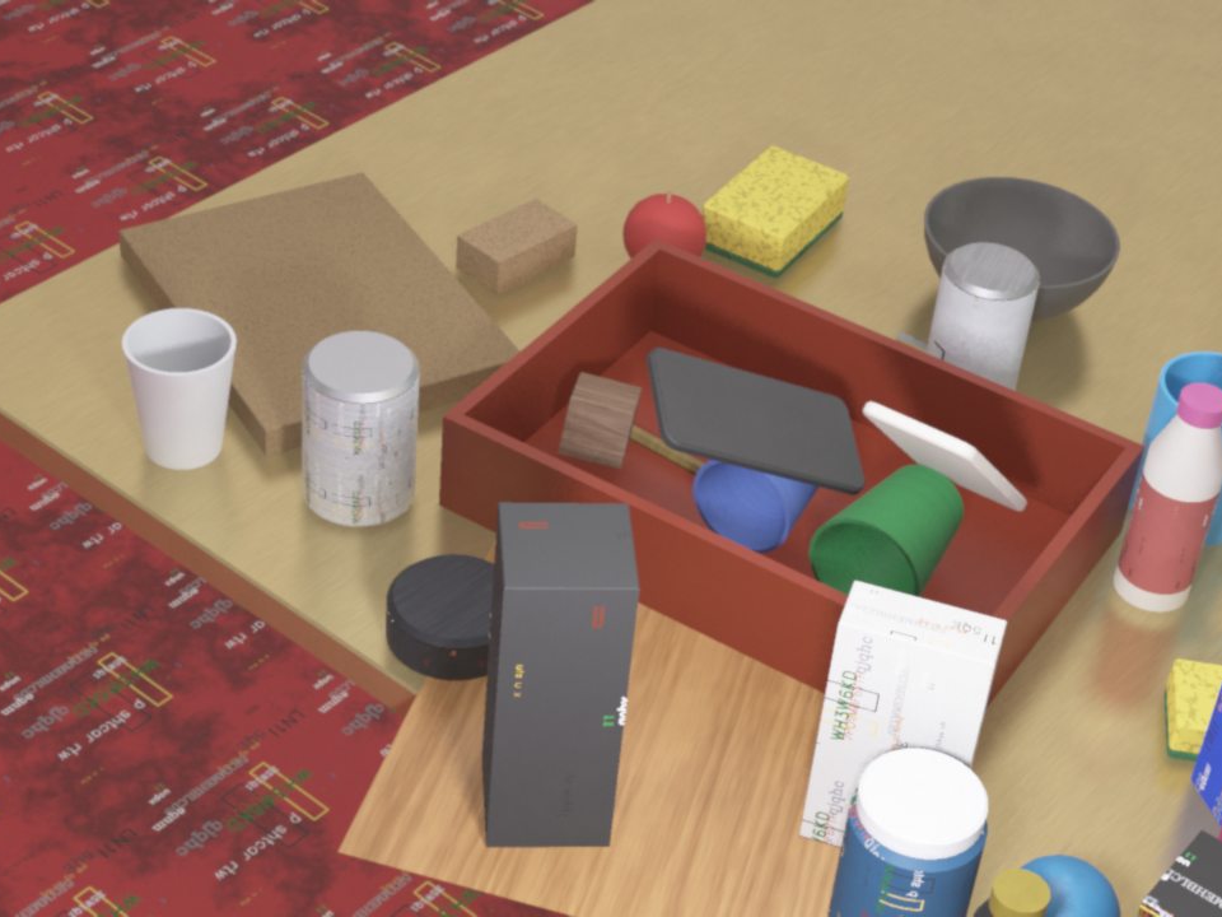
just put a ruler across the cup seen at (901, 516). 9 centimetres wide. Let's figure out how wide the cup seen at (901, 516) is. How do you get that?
Physical size ≈ 9.0 cm, as given
There's nothing to calculate: the width is 9.0 cm.
